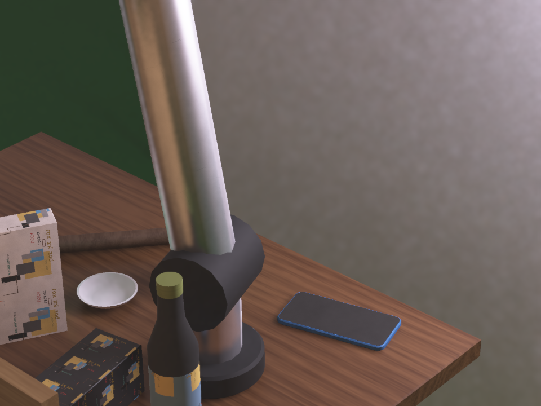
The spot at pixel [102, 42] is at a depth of 14 feet.
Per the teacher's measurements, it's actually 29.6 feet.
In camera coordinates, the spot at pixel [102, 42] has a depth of 29.6 feet.
